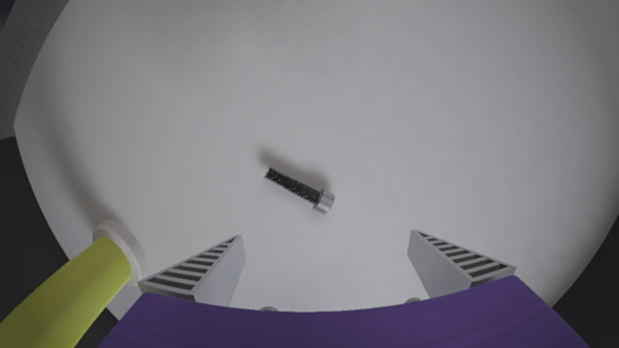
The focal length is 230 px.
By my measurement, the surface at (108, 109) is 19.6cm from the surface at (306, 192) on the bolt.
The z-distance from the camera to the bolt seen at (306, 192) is 15.4cm.
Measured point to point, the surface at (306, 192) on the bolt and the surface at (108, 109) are 19.6cm apart.
